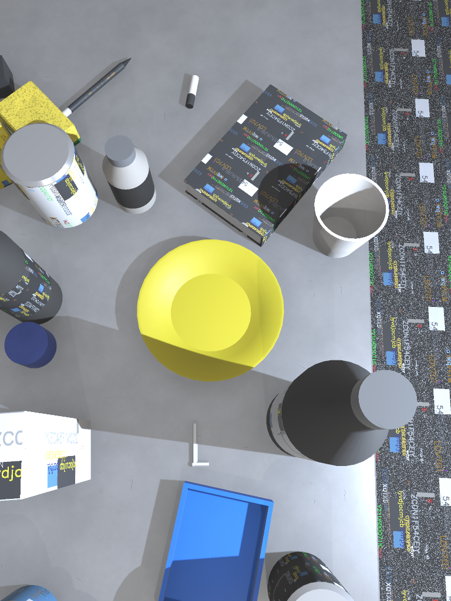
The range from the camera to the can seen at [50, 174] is 506 mm.
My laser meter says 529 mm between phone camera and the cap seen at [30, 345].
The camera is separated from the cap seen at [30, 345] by 529 mm.
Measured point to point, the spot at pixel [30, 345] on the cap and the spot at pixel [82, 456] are 128 mm apart.
